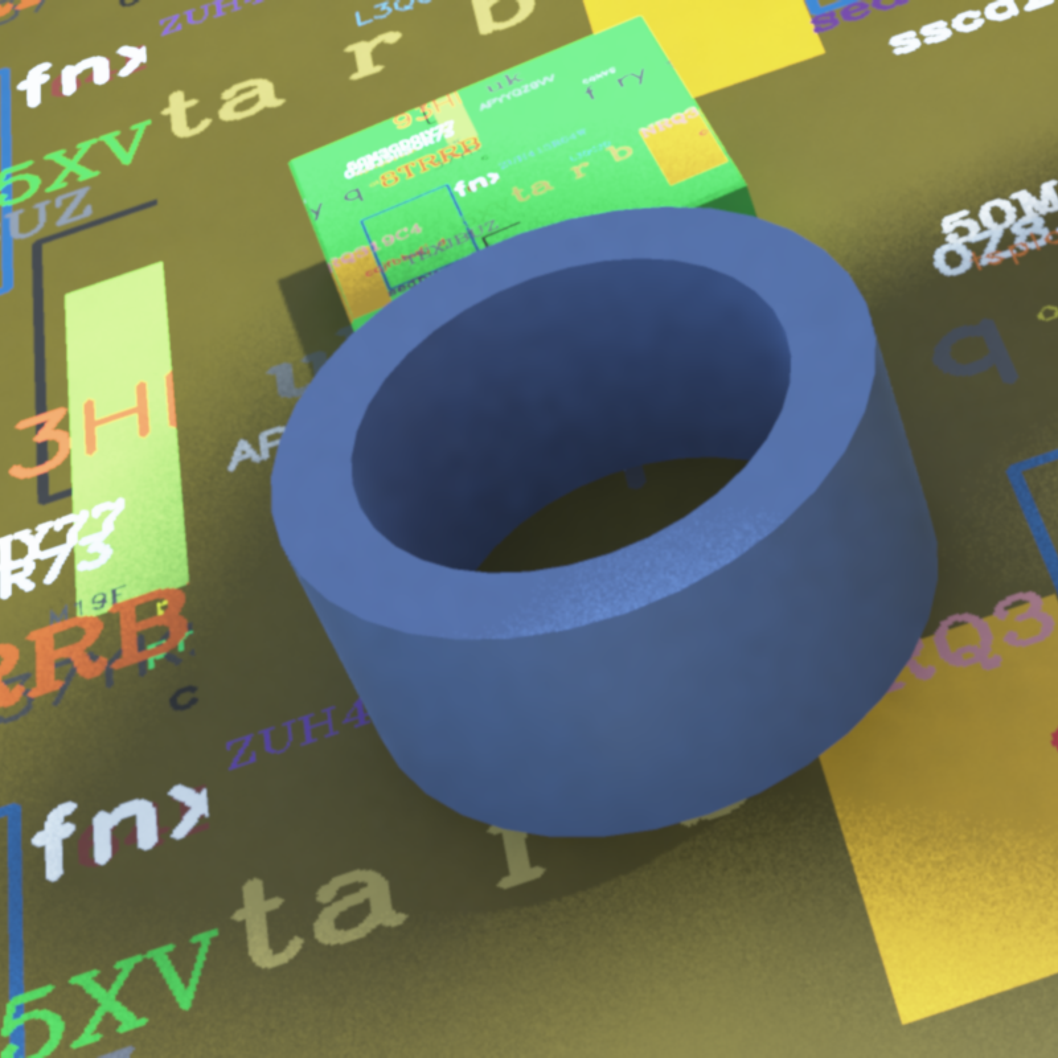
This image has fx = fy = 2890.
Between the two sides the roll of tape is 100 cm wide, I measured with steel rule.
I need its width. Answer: Roughly 100 mm. The 100 cm figure must have the wrong number or unit.
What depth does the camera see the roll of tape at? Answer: ~443 mm.
